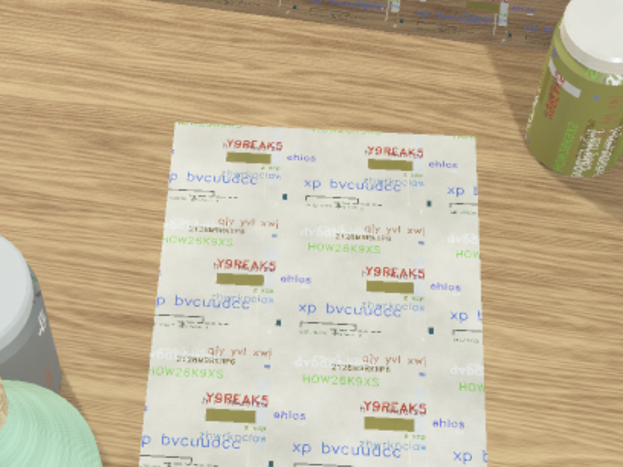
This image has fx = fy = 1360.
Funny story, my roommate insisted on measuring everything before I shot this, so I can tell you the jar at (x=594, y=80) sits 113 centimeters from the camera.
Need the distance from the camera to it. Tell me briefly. According to the information above, 113 centimeters.
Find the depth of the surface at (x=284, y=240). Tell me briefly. Depth: 119.9 centimeters.
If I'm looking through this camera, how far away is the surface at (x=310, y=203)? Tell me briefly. Depth: 122.1 centimeters.
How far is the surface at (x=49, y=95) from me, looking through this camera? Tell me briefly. 127.5 centimeters from the camera.
